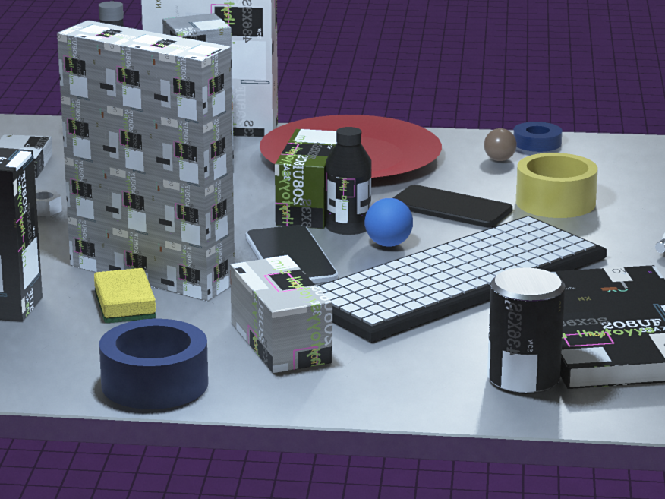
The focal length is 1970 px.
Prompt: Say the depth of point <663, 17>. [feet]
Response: 18.6 feet.

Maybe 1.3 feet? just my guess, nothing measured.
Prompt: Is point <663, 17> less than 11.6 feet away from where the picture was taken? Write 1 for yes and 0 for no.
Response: 0

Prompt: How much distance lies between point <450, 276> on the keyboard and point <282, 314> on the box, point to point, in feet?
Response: 0.9 feet.

